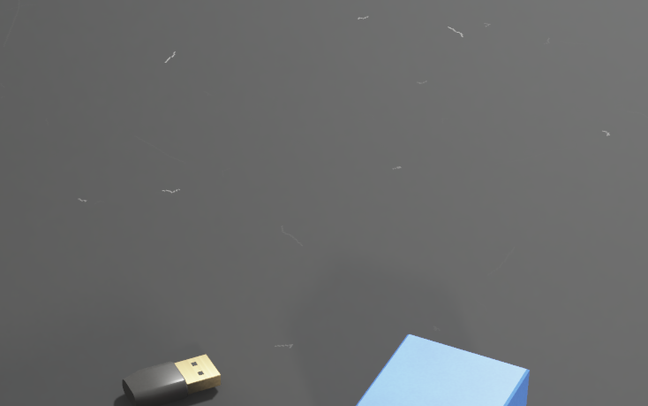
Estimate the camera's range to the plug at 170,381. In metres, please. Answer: 0.657 m
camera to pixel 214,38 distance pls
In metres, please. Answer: 0.858 m
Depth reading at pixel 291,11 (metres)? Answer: 0.878 m
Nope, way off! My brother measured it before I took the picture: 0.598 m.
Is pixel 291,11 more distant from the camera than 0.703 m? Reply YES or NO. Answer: NO
